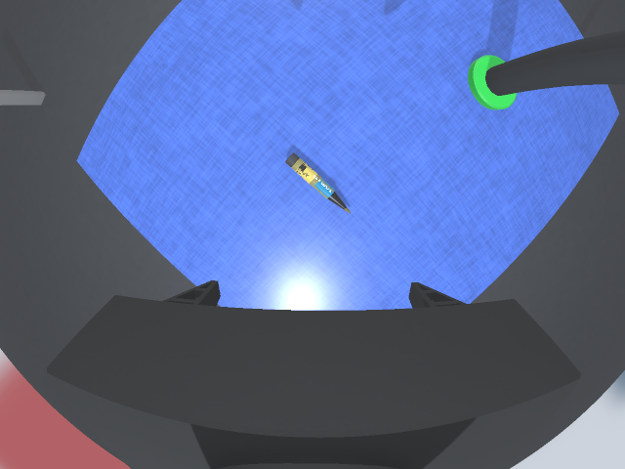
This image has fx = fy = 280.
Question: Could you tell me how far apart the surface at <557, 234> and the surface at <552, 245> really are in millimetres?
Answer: ~66 millimeters

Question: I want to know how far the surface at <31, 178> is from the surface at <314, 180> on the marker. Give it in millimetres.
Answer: ~1918 millimeters

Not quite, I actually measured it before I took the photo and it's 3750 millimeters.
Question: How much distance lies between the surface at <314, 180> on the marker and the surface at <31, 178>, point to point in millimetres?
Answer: 3750 millimeters

